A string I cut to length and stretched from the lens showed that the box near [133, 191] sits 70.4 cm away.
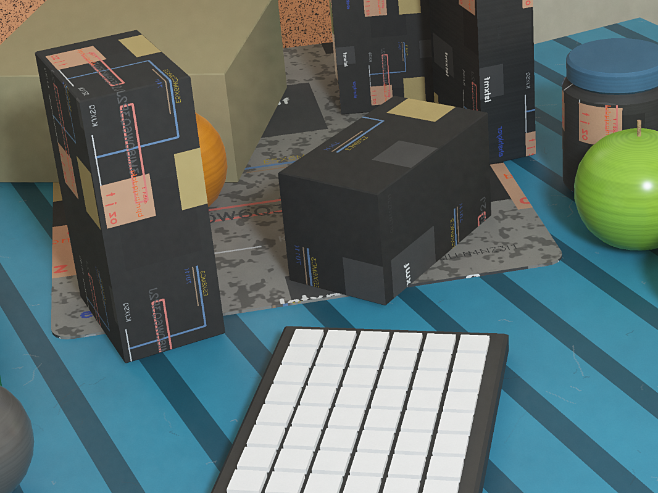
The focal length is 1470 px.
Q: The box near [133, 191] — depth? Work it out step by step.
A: Depth ≈ 70.4 cm (given)
There's nothing to calculate: the depth is 70.4 cm.
